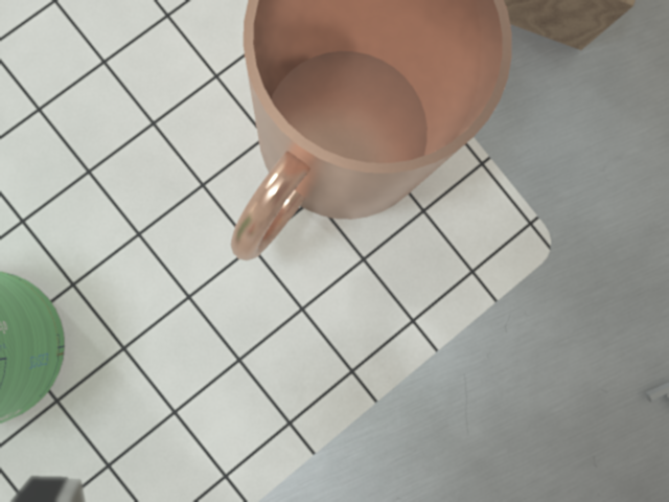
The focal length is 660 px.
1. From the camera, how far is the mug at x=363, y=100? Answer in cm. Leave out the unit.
30.9
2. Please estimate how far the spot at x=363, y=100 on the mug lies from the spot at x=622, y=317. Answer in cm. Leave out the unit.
15.9
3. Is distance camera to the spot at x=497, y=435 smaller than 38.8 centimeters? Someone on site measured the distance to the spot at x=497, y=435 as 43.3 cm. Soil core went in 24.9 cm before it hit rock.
no
